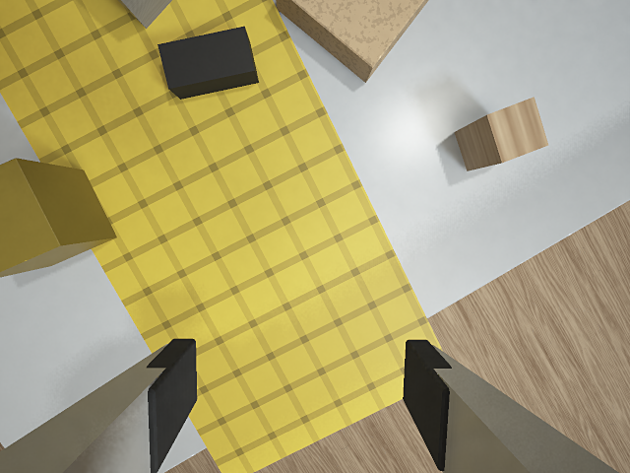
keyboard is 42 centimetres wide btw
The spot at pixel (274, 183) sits 24 centimetres from the camera.
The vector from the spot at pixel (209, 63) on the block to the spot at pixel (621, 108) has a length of 32 centimetres.
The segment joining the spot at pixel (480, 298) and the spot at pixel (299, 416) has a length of 88 centimetres.
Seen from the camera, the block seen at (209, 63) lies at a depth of 22 centimetres.
